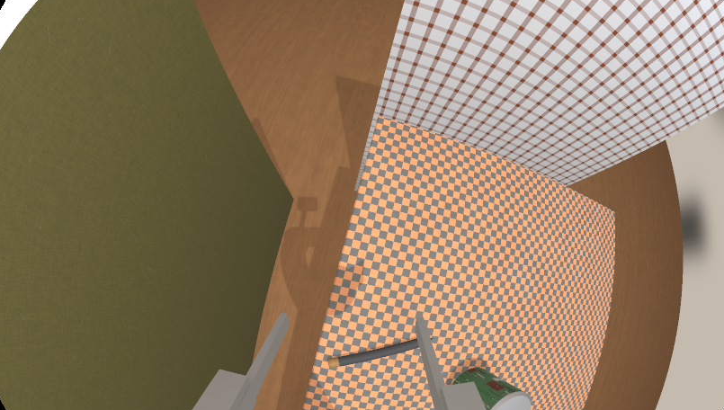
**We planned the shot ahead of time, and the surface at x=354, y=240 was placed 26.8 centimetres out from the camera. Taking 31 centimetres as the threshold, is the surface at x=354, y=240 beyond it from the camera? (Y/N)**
N

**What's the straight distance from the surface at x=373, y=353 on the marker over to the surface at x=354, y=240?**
approximately 12.1 centimetres

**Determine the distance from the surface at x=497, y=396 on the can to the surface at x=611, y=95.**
approximately 41 centimetres

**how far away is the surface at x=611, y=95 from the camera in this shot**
approximately 22.1 centimetres

